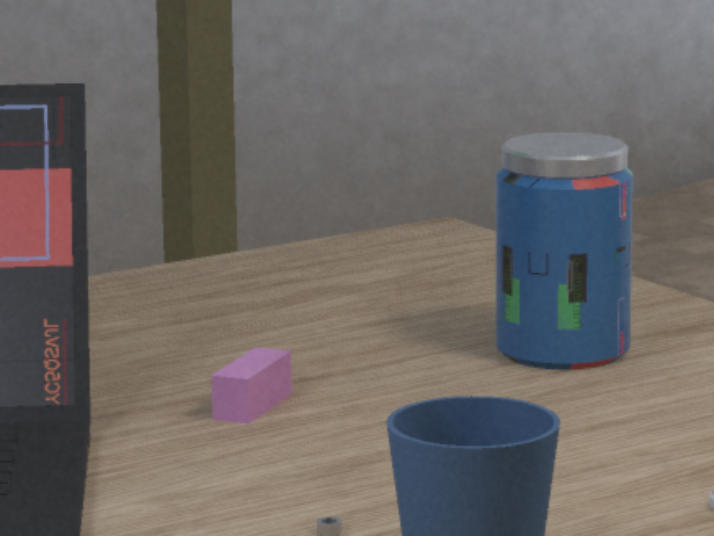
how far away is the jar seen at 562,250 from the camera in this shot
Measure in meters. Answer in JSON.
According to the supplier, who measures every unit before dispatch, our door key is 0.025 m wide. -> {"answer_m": 1.76}
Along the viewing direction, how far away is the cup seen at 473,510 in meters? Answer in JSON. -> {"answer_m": 1.31}
